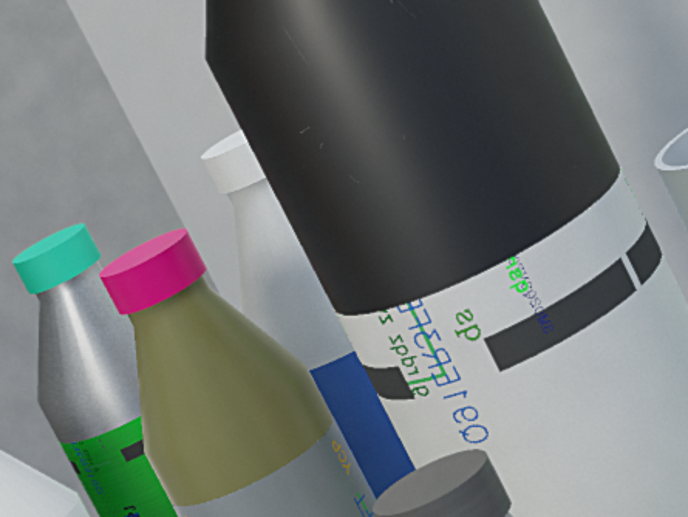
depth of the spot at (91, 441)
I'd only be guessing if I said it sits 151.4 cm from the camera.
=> 108.5 cm
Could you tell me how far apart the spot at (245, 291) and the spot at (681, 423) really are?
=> 22 cm
